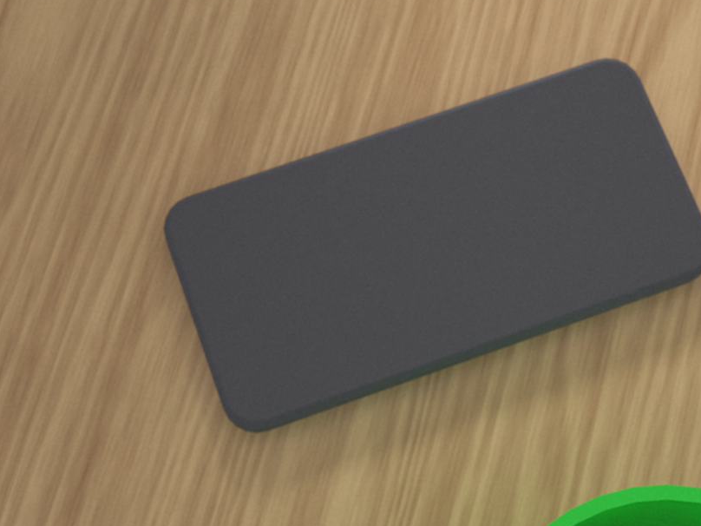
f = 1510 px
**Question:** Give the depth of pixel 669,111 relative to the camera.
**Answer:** 44 centimeters

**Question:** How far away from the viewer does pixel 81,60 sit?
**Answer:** 44 centimeters

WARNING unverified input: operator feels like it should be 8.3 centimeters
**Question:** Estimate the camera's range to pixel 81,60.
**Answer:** 44 centimeters

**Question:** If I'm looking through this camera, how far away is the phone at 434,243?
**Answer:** 41.9 centimeters

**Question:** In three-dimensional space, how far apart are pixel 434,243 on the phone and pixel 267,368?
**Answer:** 5.8 centimeters

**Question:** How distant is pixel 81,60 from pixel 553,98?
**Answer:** 13.7 centimeters

